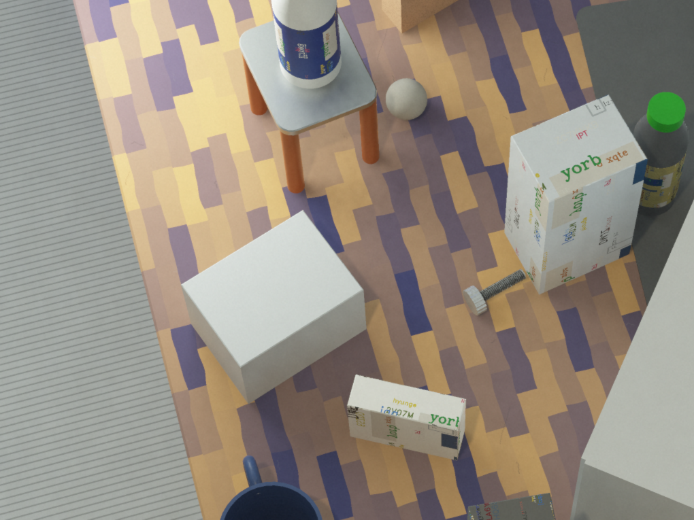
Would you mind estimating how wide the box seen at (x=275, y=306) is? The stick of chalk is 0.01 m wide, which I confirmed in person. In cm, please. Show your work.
Depth ≈ 168.5 cm
Endpoints: (209, 348), (342, 262)
Span in pixels = sqrt((342 - 209)^2 + (348 - 262)^2) = 158 px
Focal length ≈ 2090 px
True span = depth * span in pixels / focal length = 168.5 * 158 / 2090 = 12.7 cm
